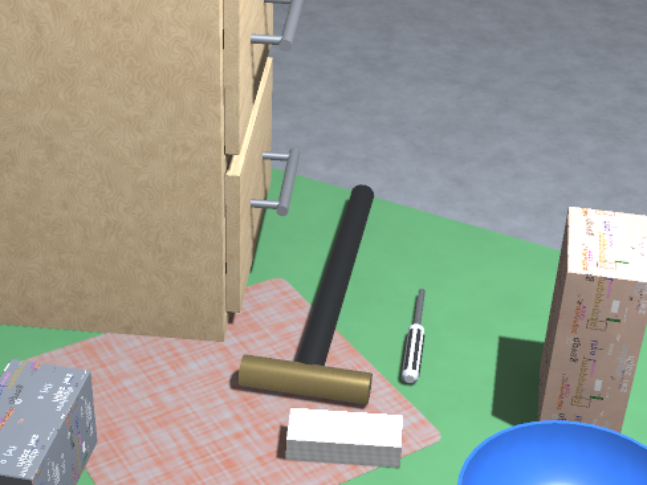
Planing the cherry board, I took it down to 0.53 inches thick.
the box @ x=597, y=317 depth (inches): 35.8
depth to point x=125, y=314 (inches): 42
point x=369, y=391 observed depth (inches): 39.6
